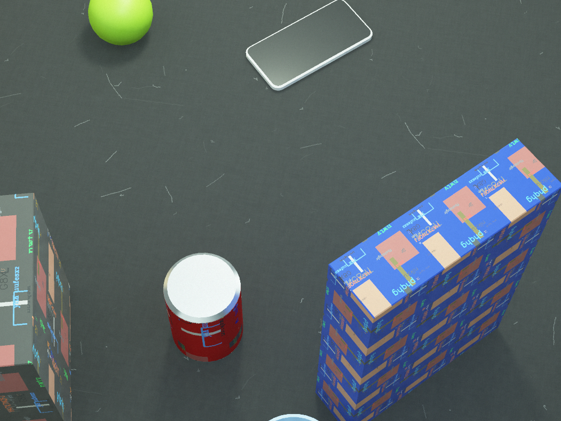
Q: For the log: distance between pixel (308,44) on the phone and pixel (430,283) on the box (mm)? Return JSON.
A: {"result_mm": 530}
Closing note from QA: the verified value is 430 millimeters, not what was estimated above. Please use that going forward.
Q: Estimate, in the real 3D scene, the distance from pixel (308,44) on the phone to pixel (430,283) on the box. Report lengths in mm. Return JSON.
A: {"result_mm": 430}
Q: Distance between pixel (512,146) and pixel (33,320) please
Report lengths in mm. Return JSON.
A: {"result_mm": 347}
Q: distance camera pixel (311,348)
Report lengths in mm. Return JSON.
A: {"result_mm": 918}
